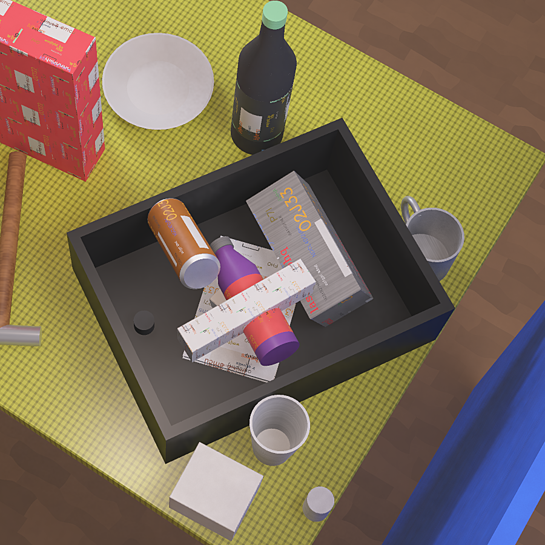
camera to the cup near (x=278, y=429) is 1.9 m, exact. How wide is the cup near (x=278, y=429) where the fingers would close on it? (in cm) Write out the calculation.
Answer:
Depth = 190.0 cm, as given
Endpoints: (253, 450), (299, 403)
Size in pixels = √((299 − 253)² + (450 − 403)²) = 66 px
Focal length ≈ 1230 px
Physical size = depth × size in pixels / focal length = 190.0 × 66 / 1230 = 10.2 cm
